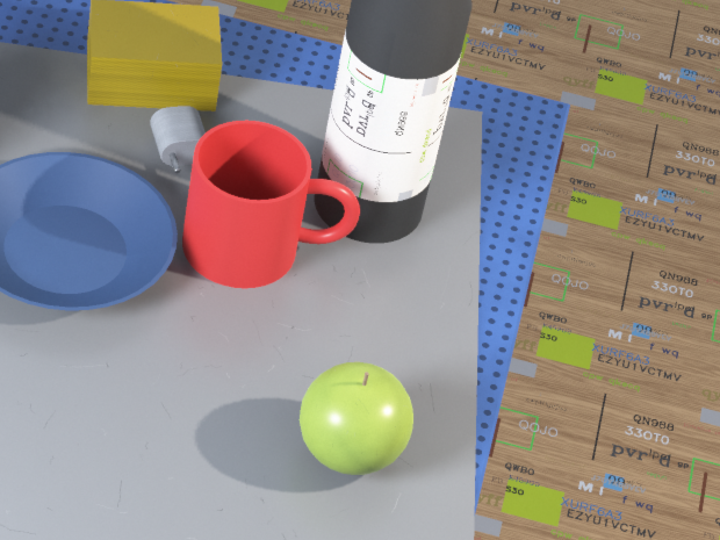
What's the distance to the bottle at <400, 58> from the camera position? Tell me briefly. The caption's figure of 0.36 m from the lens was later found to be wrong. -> Around 1.51 m.
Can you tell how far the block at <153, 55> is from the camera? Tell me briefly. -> Depth: 1.66 m.
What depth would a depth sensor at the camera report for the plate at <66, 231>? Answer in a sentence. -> It's about 1.59 m away.
